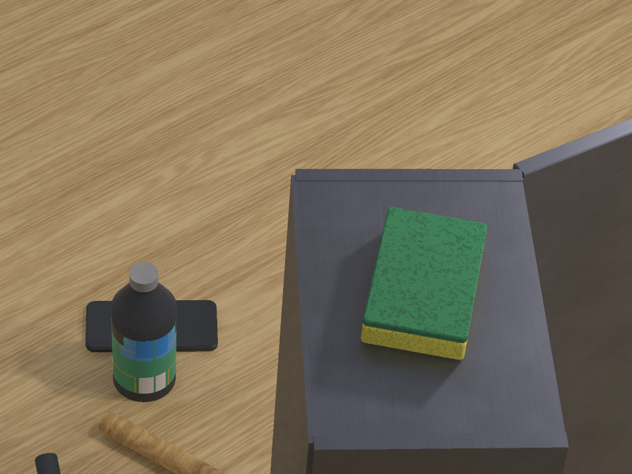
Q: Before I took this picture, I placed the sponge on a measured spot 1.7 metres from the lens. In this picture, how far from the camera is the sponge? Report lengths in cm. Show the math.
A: Depth = 170.0 cm (given)
So the depth is 170.0 cm.
